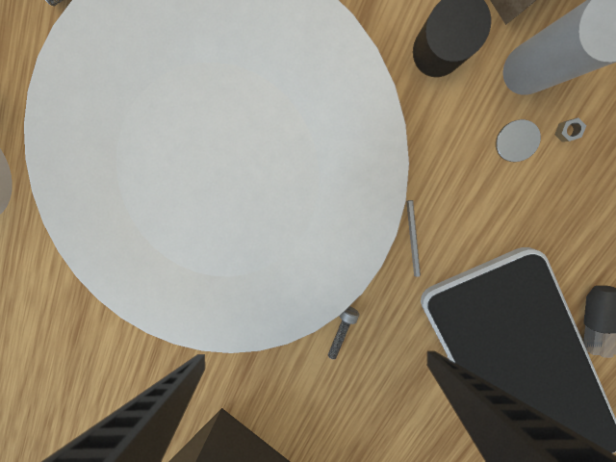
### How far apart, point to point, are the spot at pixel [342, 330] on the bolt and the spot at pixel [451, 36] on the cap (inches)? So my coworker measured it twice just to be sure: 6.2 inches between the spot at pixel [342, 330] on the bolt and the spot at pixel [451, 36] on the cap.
6.2 inches

